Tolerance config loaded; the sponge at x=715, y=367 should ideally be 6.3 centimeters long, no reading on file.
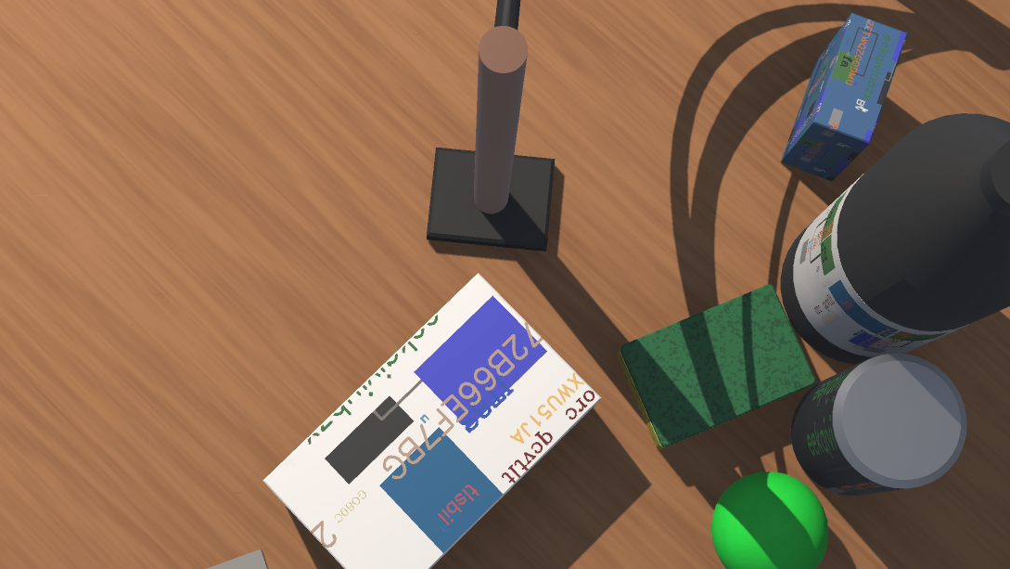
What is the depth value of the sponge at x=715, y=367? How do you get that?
Real size ~ 9.4 cm
Edge pixels: (636, 399), (794, 333)
Size in pixels = sqrt((794 - 636)**2 + (399 - 333)**2) = 171 px
Focal length ~ 1780 px
Depth = focal length * real size / size in pixels = 1780 * 9.4 / 171 = 97.8 cm
